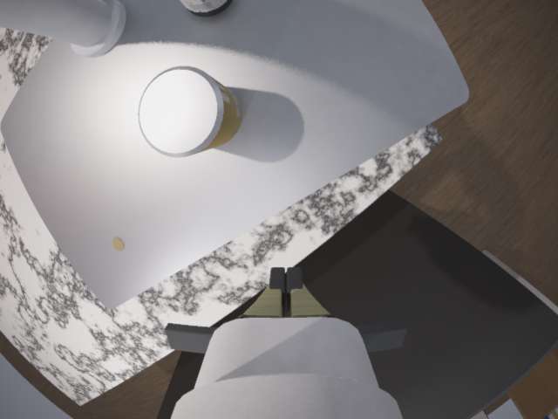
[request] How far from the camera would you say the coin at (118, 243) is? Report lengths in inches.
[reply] 13.1 in
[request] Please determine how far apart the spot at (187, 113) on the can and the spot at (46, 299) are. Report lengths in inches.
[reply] 21.6 in
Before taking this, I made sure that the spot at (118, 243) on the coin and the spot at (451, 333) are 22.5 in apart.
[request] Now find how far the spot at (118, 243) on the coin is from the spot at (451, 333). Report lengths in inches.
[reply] 22.5 in
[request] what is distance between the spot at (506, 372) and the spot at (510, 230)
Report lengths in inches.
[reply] 53.3 in
